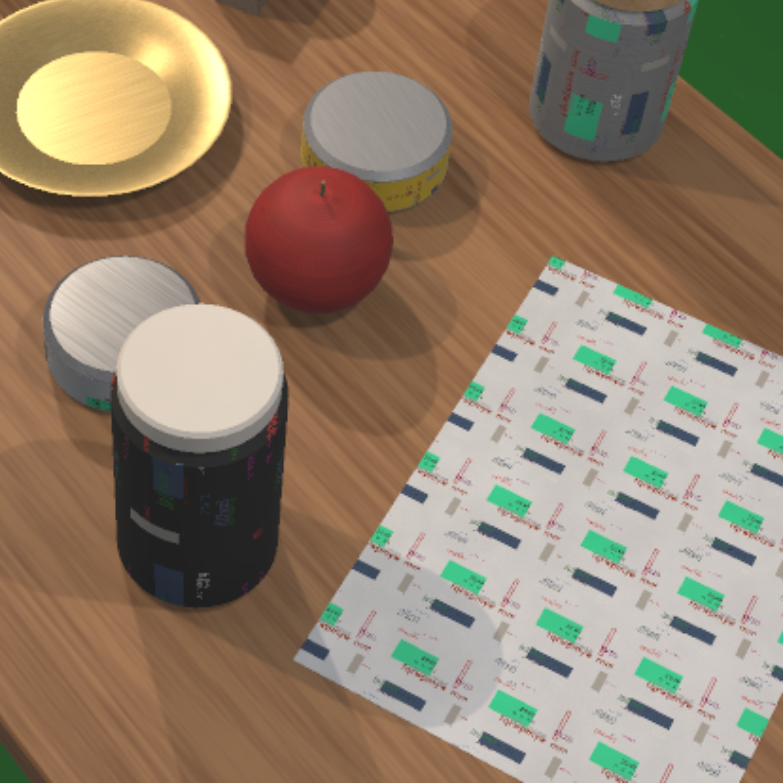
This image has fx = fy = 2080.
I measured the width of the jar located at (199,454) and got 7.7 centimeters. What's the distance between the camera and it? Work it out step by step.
Actual span = 7.7 cm (from the question)
Edges: (114, 455), (282, 455)
Span in the image = 282 − 114 = 168 px
Depth = focal length × actual span / span in the image = 2080 × 7.7 / 168 = 95.3 cm
